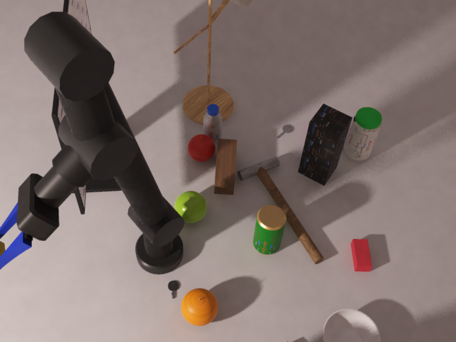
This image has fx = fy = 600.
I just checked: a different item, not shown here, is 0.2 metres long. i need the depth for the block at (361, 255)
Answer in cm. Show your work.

Real size ≈ 7.7 cm
Opposite edges: (359, 239), (363, 271)
Size in the image = √((363 - 359)² + (271 - 239)²) = 32 px
Distance = focal length × real size / size in the image = 600 × 7.7 / 32 = 144.4 cm
